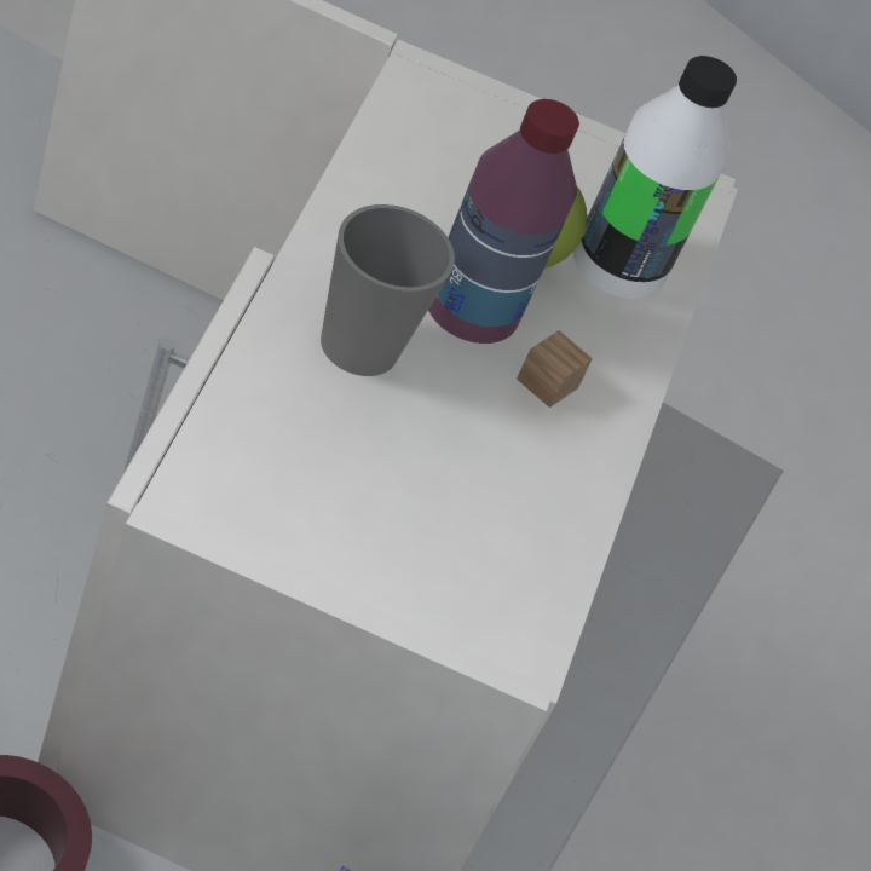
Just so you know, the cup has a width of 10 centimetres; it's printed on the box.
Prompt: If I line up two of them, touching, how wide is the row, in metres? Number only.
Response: 0.2

